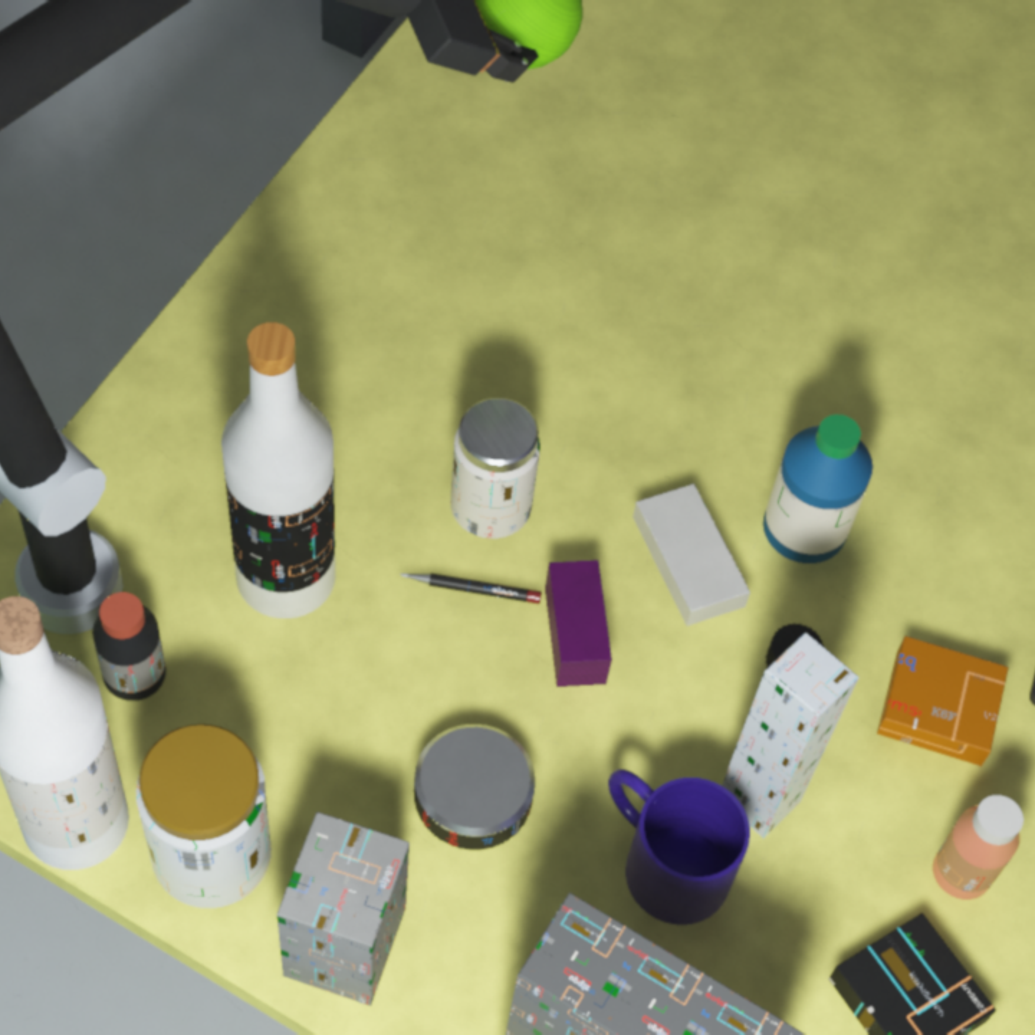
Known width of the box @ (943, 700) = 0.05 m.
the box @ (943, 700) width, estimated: 0.05 m.
